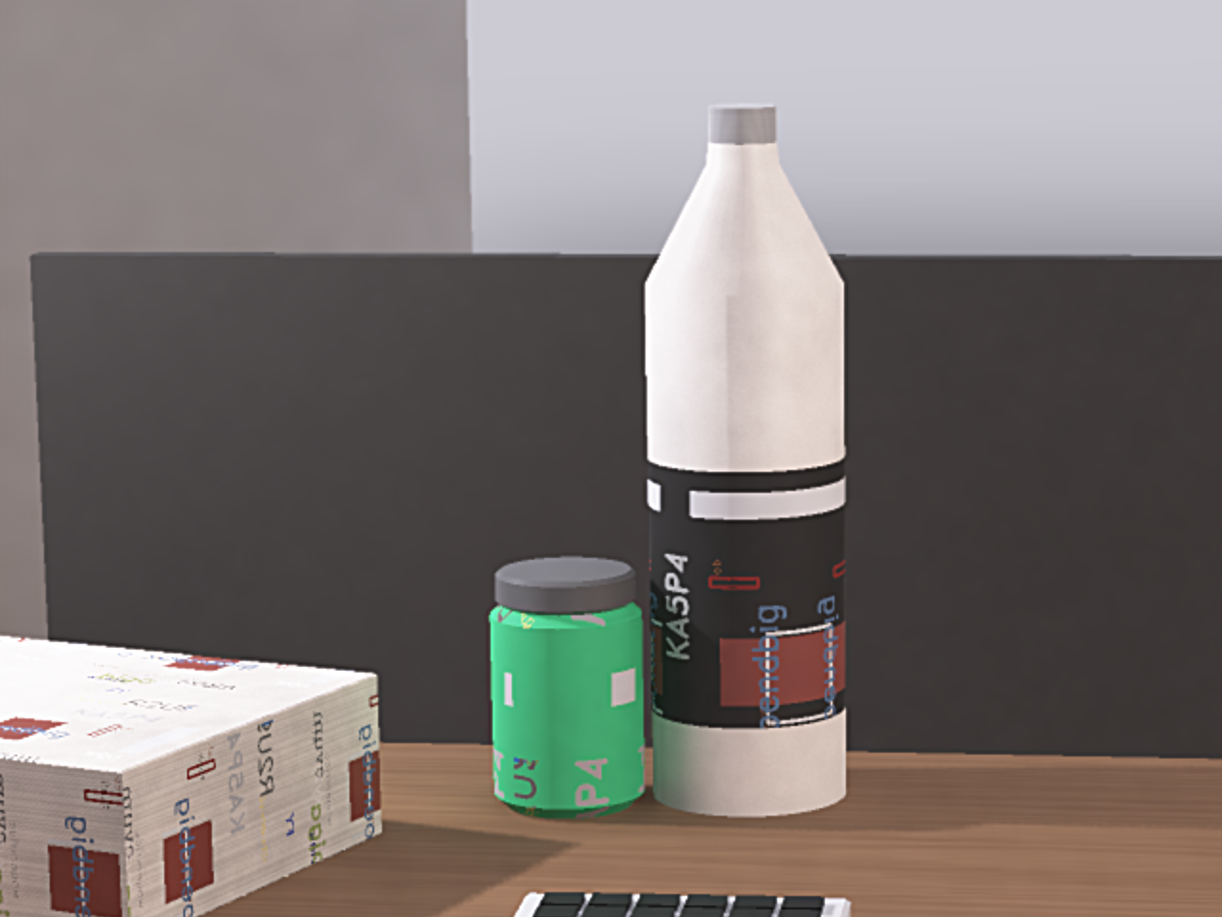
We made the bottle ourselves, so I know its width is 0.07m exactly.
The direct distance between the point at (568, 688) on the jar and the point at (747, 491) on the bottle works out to 0.1m.
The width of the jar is 0.05m.
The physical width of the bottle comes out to 0.07m.
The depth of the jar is 1.32m.
